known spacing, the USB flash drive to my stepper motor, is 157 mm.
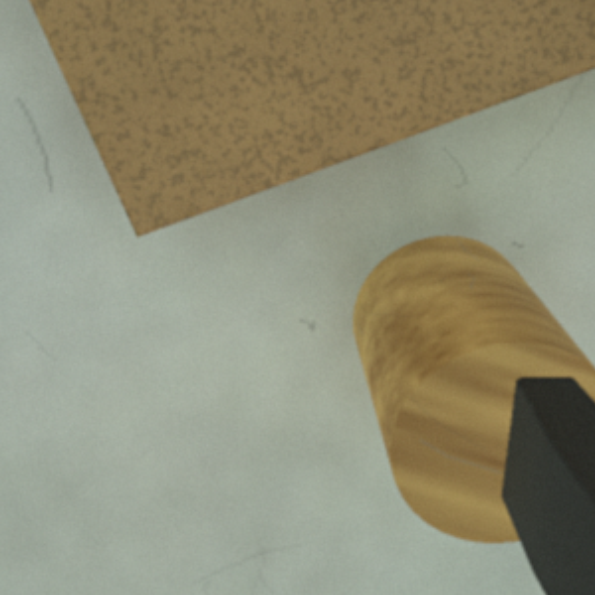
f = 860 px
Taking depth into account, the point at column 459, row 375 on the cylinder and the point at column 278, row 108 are 59 mm apart.
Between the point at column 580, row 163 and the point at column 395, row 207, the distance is 41 mm.
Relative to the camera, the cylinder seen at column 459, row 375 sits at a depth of 149 mm.
